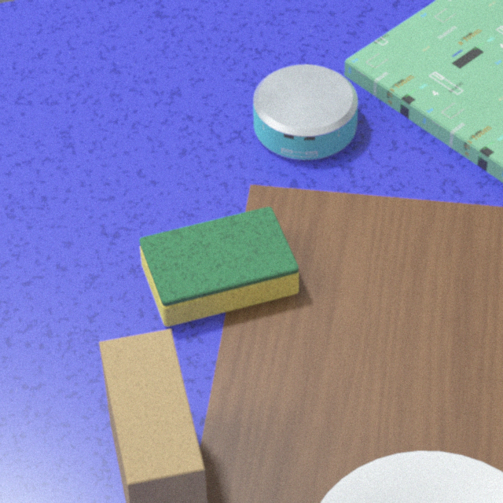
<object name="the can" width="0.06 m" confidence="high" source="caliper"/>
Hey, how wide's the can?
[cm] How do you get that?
Actual span ≈ 6.0 cm (as stated)
There's nothing to calculate: the width is 6.0 cm.
